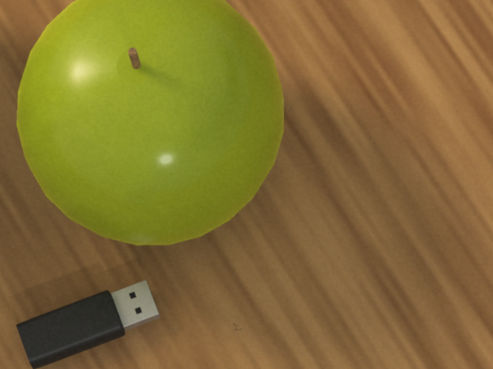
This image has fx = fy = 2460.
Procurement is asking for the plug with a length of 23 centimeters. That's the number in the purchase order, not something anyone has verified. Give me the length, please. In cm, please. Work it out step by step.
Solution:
Distance from the camera ≈ 75.6 cm
Endpoints: (23, 347), (153, 298)
Apparent span = √((153 - 23)² + (347 - 298)²) = 139 px
True span = distance from the camera · apparent span / focal length = 75.6 · 139 / 2460 = 4.3 cm
